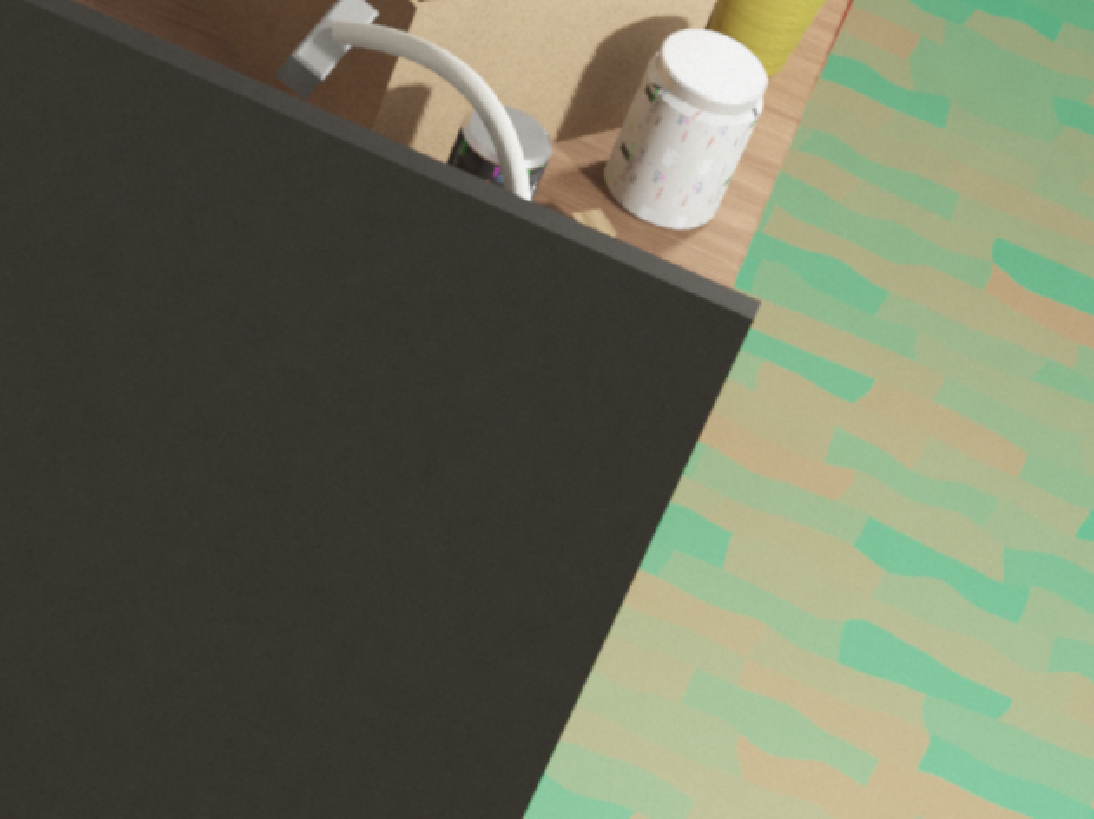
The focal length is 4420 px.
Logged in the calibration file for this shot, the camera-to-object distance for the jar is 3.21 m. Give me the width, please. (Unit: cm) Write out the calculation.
Depth = 321.0 cm (your figure)
Opposite edges: (632, 106), (740, 152)
Span in pixels = sqrt((740 - 632)**2 + (152 - 106)**2) = 117 px
Real span = depth * span in pixels / focal length = 321.0 * 117 / 4420 = 8.5 cm
